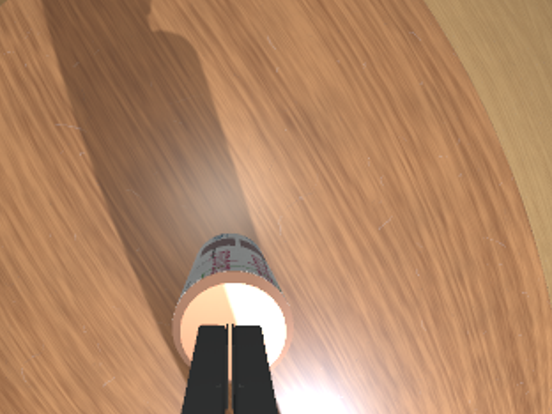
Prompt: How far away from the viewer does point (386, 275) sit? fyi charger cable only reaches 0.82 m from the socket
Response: ~0.305 m.

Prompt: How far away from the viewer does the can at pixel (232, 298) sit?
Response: ~0.154 m.

